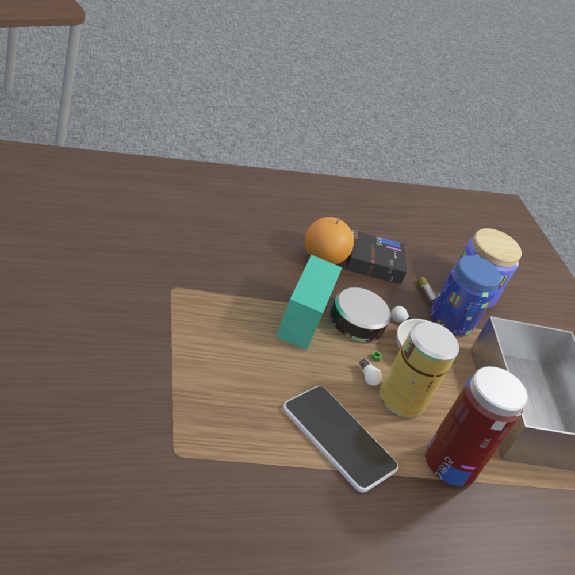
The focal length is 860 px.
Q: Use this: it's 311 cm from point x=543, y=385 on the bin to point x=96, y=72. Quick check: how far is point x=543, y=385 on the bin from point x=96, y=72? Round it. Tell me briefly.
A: Straight-line distance, point x=543, y=385 on the bin to point x=96, y=72: 311 cm.
